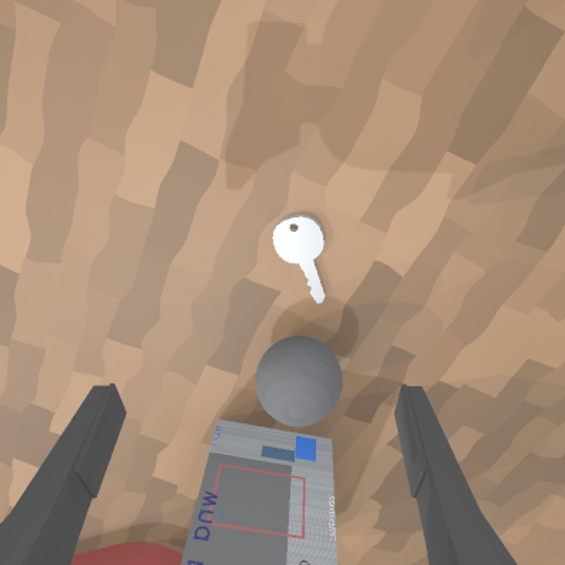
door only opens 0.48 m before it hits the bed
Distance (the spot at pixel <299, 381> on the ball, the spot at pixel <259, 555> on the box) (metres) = 0.082
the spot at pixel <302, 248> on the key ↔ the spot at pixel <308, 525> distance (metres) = 0.136
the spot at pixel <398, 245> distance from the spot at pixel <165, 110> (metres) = 0.116
